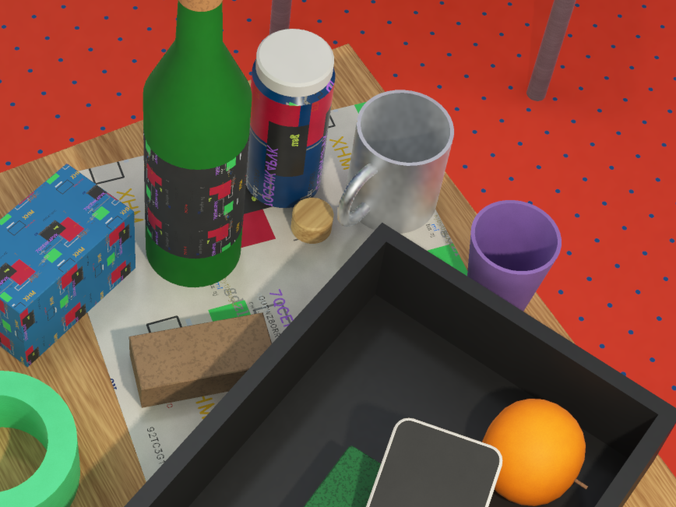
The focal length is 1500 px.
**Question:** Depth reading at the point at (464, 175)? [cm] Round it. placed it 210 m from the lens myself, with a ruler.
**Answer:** I think there's been a mix-up: it looks like 206 centimetres, not 210 m.

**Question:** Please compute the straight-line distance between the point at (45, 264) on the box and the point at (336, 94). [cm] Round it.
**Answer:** 34 centimetres

